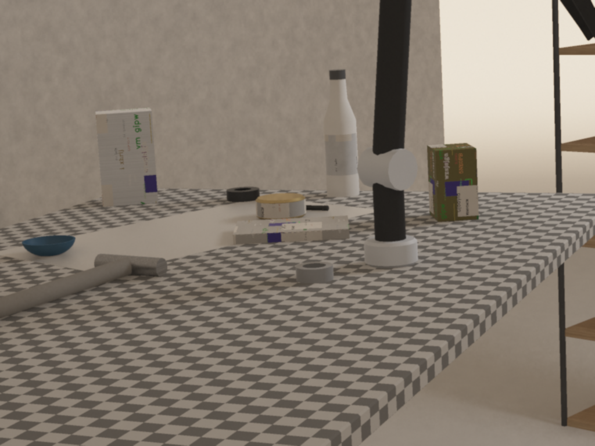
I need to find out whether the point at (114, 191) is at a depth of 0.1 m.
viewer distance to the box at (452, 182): 2.26 m.
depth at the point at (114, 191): 2.62 m.
